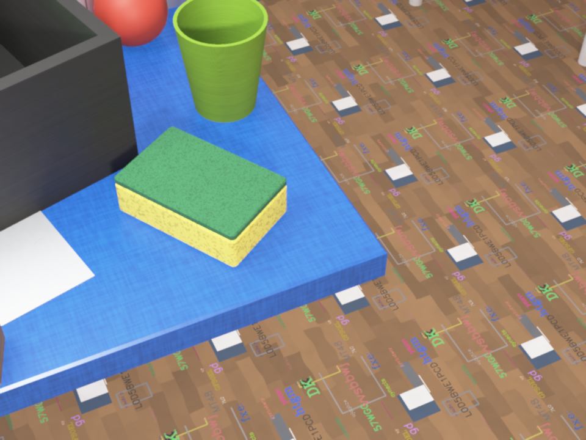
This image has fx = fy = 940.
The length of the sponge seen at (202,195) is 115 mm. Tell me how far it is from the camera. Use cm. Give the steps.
Actual size = 11.5 cm (as stated)
Edge pixels: (134, 159), (270, 228)
Apparent size = √((270 - 134)² + (228 - 159)²) = 153 px
Depth = focal length × actual size / apparent size = 940 × 11.5 / 153 = 70.7 cm
